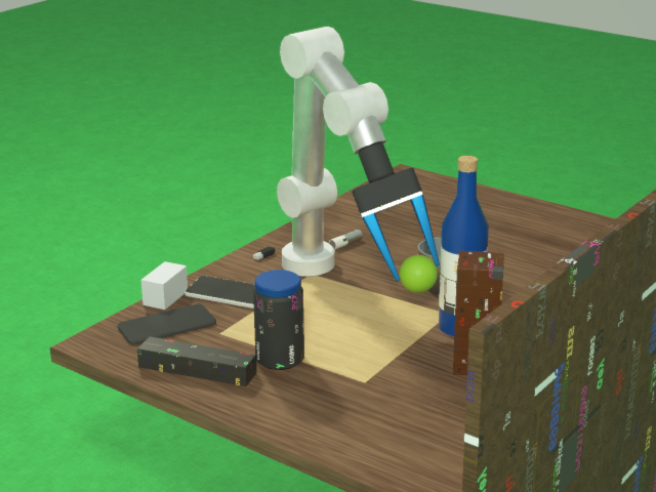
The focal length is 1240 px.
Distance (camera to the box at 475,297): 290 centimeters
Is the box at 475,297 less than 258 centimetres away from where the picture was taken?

No.

